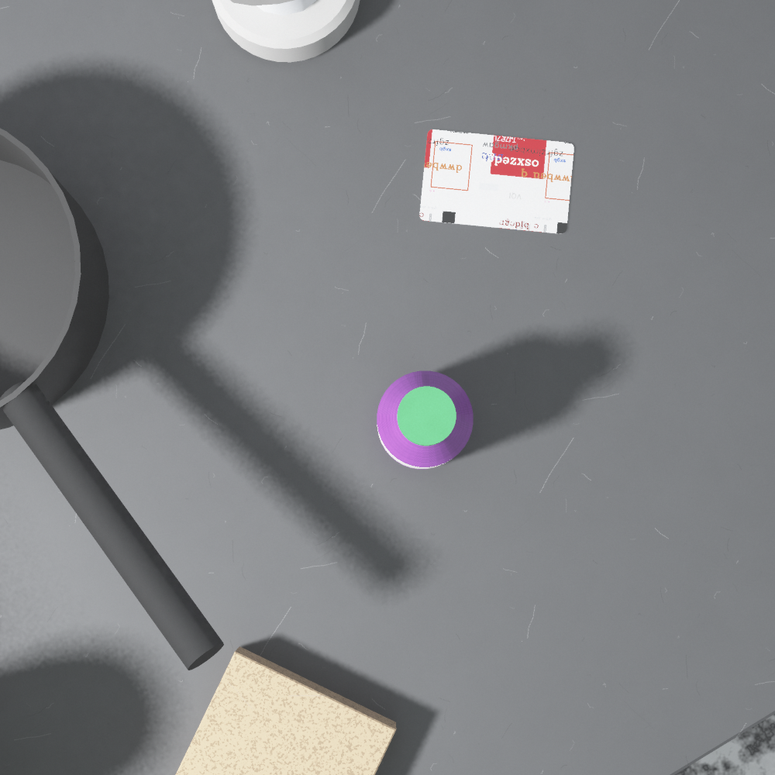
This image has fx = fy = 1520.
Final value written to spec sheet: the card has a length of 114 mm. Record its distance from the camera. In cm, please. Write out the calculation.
Actual size = 11.4 cm, as given
Edges: (423, 174), (570, 188)
Size in the image = √((570 - 423)² + (188 - 174)²) = 148 px
Depth = focal length · actual size / size in the image = 1520 · 11.4 / 148 = 117.1 cm
